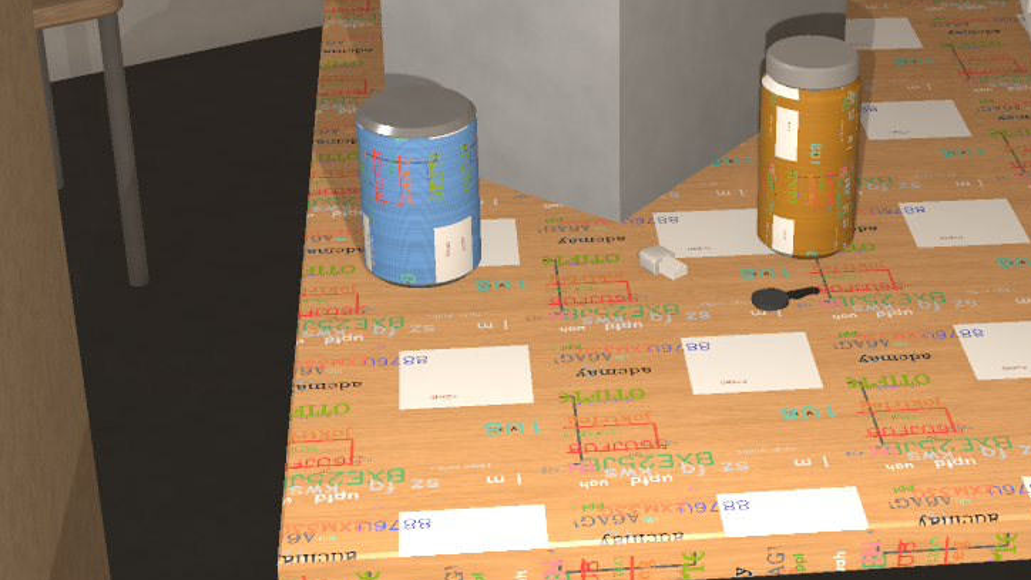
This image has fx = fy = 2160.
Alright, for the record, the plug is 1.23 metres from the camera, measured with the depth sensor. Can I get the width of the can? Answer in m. 0.06 metres wide.
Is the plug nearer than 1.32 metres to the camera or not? yes
